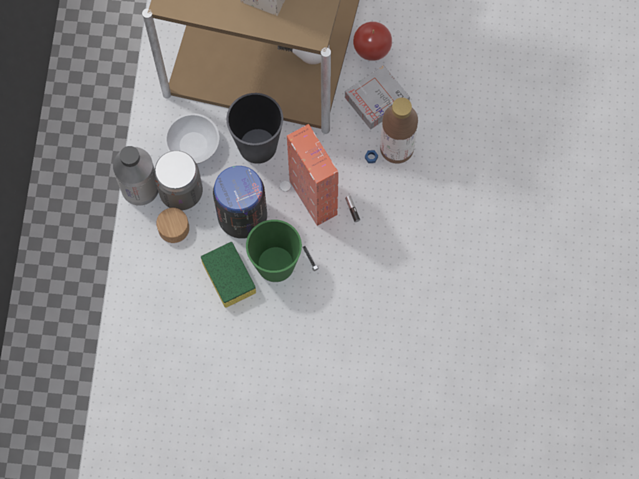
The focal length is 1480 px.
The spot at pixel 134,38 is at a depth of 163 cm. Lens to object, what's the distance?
163 cm
